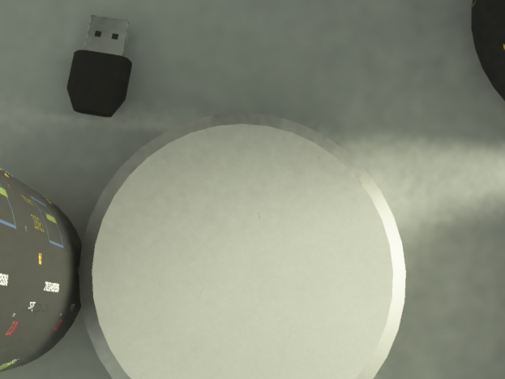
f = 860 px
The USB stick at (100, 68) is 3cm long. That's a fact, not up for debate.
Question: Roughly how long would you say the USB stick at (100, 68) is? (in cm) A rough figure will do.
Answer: 3cm

